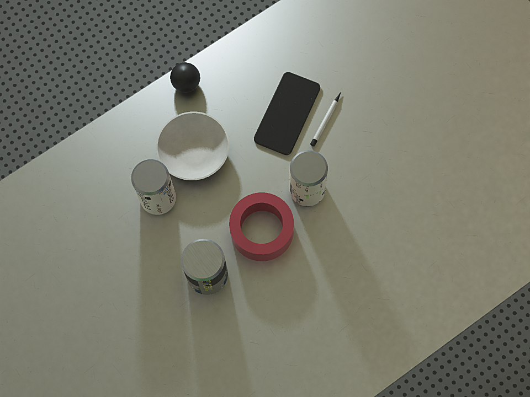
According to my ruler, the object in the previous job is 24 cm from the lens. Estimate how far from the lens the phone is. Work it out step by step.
True span ~ 7.6 cm
Endpoints: (269, 105), (305, 121)
Span in the image = sqrt((305 - 269)**2 + (121 - 105)**2) = 39 px
Focal length ~ 1000 px
Distance = focal length * true span / span in the image = 1000 * 7.6 / 39 = 194.9 cm
